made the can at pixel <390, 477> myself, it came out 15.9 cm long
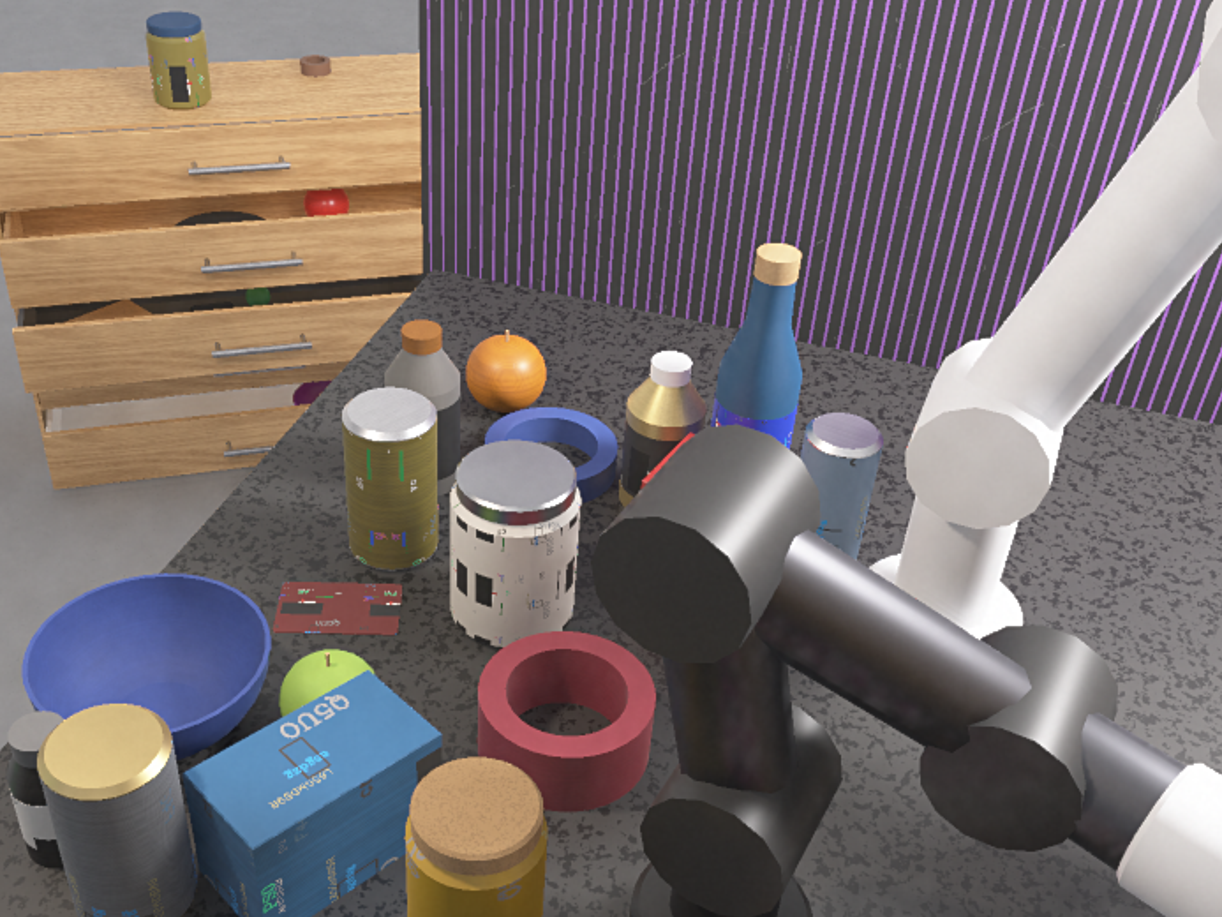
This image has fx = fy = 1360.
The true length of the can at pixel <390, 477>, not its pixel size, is 15.9 cm.
